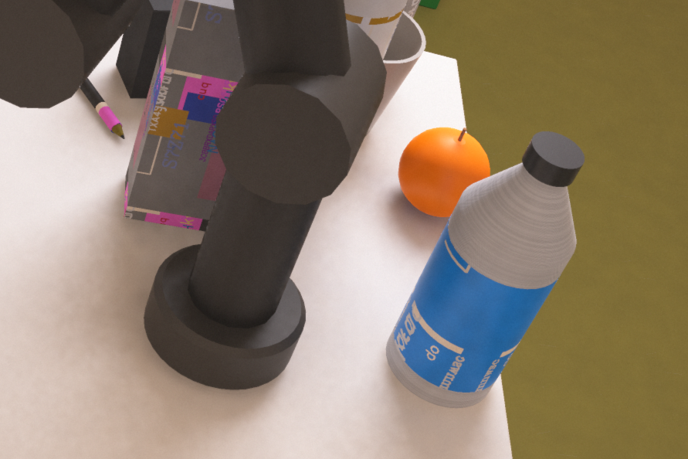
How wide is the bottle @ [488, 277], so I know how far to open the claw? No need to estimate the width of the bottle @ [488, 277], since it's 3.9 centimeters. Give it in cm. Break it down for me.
Physical size ≈ 3.9 cm (from the question)
Answer: 3.9 cm
